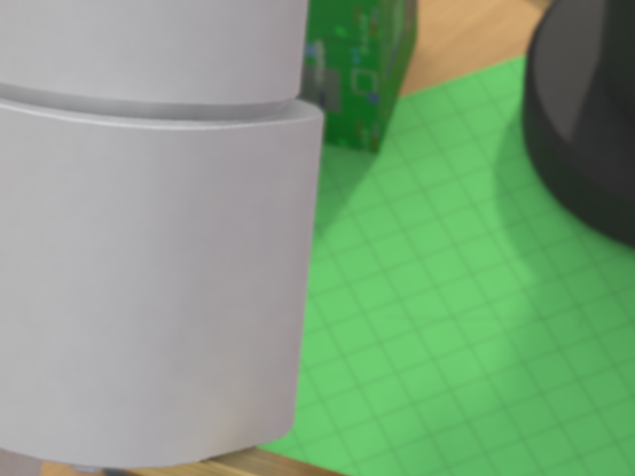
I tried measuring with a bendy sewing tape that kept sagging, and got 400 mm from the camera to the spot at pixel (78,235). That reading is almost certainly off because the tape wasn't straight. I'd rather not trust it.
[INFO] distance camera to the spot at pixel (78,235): 354 mm
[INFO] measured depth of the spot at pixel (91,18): 352 mm
